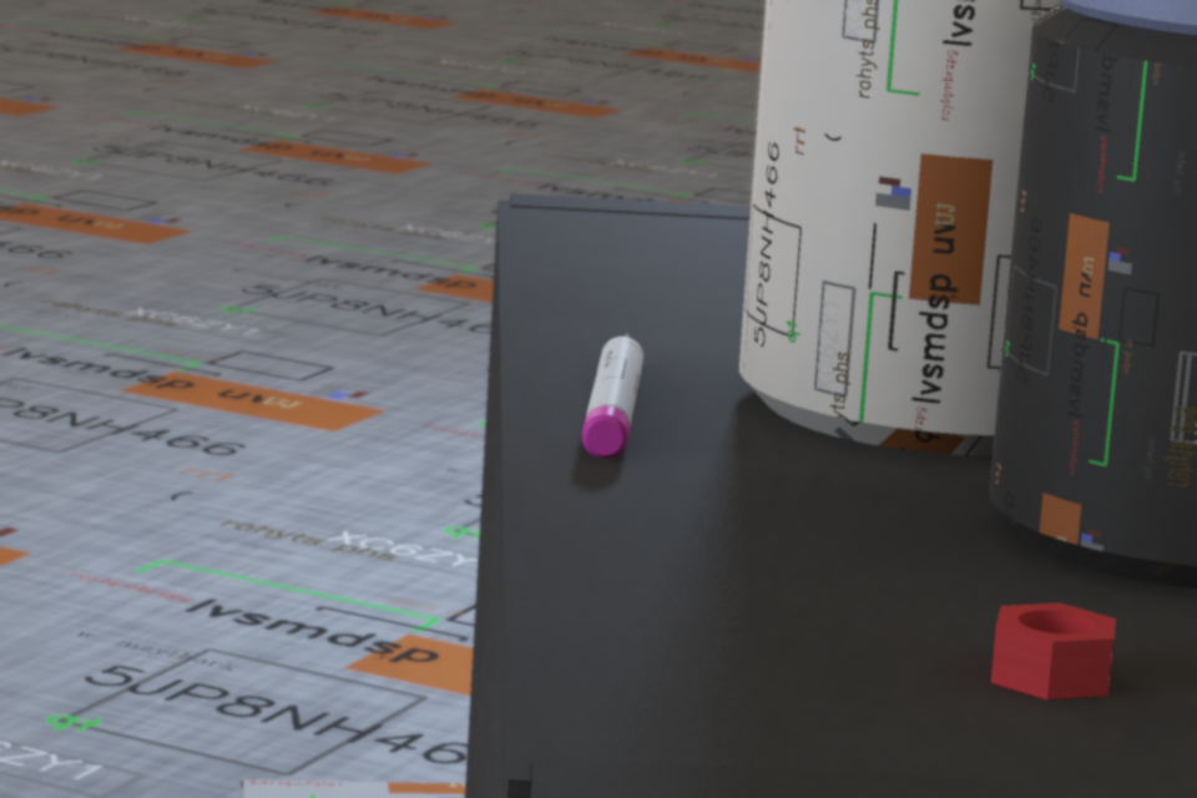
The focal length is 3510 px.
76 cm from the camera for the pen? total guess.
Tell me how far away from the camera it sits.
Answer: About 71.8 cm from the camera.
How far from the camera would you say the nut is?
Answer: Close to 57.4 cm.
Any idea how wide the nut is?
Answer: I'd say 1.9 cm.
